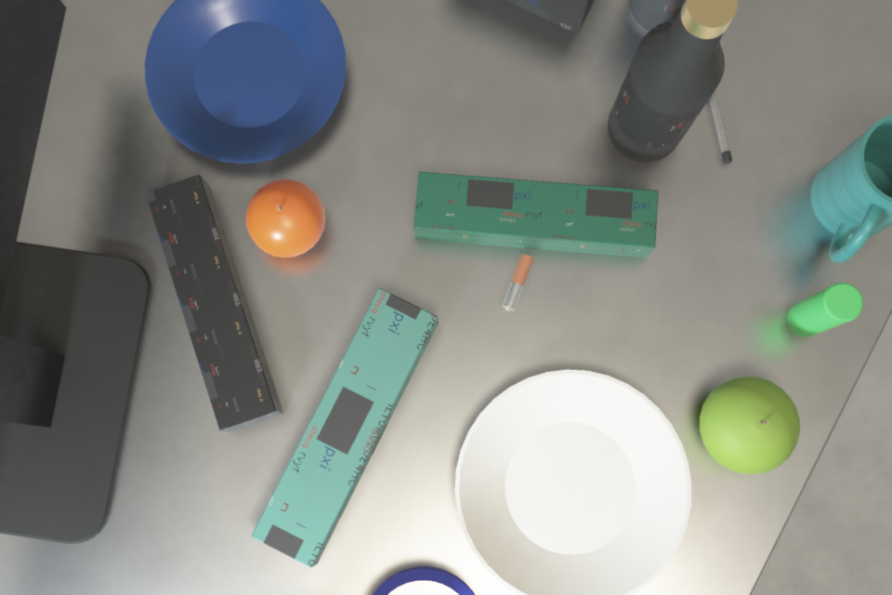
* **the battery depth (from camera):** 855 millimeters
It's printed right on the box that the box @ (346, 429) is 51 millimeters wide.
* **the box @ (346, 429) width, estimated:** 51 millimeters
